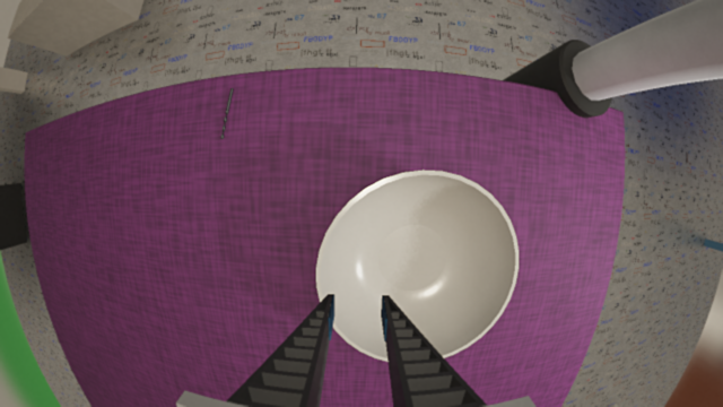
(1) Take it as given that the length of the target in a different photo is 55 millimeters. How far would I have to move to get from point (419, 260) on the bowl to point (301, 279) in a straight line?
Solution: Around 114 millimeters.
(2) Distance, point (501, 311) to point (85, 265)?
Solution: Around 530 millimeters, point to point.
